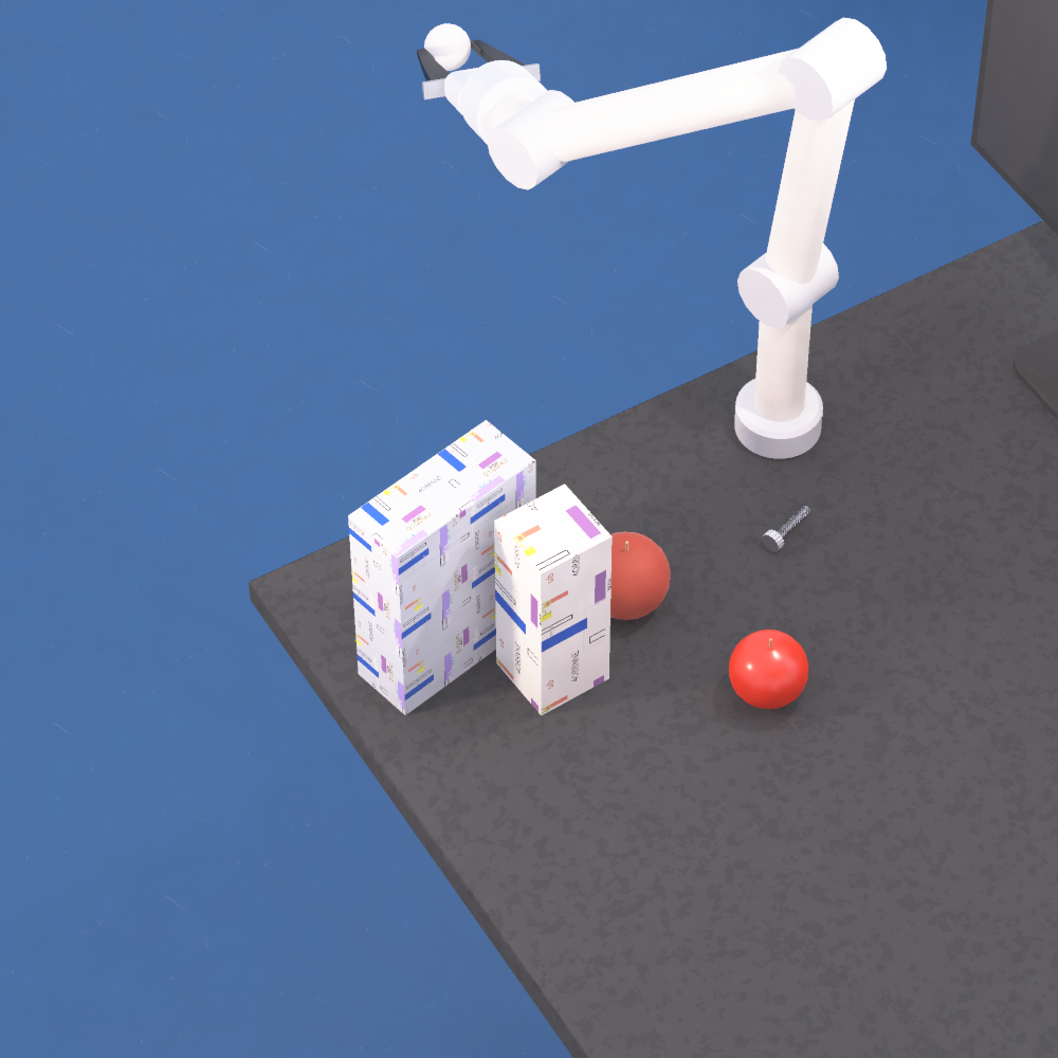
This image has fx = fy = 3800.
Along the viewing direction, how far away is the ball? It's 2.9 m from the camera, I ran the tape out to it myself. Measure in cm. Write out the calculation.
Distance ≈ 290.0 cm (as stated)
Answer: 290.0 cm
